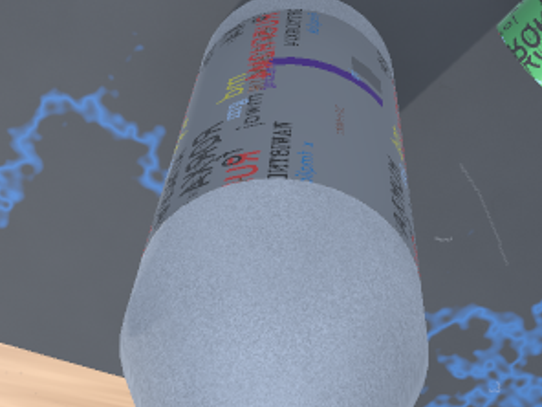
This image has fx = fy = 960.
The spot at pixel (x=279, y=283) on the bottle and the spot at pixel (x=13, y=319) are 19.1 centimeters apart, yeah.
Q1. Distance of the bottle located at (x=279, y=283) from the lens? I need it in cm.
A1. It's 14.8 cm away.

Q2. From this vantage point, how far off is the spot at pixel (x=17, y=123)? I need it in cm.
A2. Depth: 28 cm.

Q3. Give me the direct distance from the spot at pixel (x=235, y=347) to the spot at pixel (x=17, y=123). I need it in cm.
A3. I get 15.9 cm.

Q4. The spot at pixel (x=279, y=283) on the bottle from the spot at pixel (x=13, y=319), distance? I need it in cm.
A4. It's 19.1 cm.

